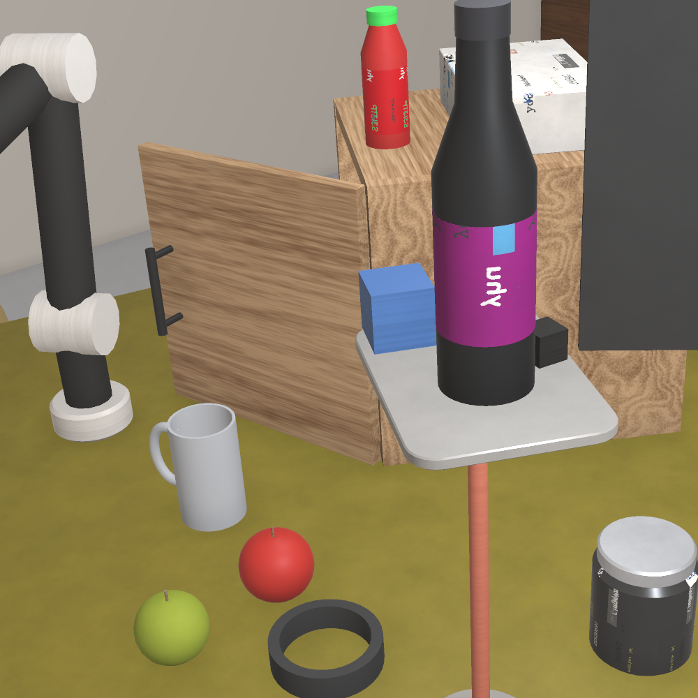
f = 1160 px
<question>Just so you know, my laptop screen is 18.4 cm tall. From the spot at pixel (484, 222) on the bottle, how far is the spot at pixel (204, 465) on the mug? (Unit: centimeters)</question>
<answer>approx. 53.3 cm</answer>
